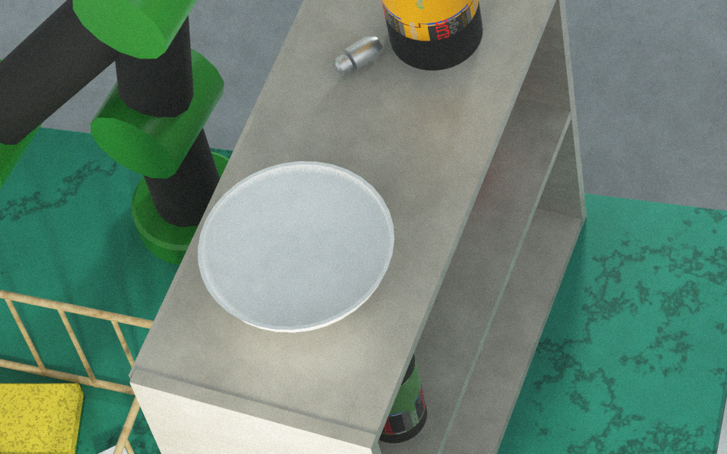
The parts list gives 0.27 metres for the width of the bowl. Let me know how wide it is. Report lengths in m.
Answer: 0.27 metres
